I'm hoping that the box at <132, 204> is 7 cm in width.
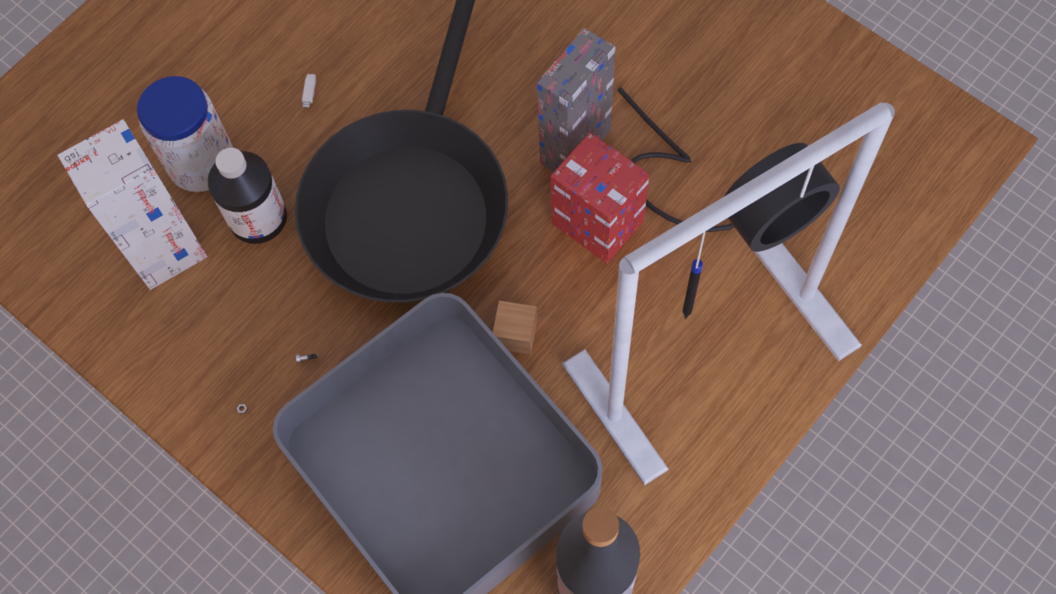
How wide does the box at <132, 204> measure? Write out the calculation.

Depth ~ 138.5 cm
Opposite edges: (101, 225), (164, 186)
Apparent size = sqrt((164 - 101)**2 + (225 - 186)**2) = 74 px
Focal length ~ 1360 px
Actual size = depth * apparent size / focal length = 138.5 * 74 / 1360 = 7.5 cm
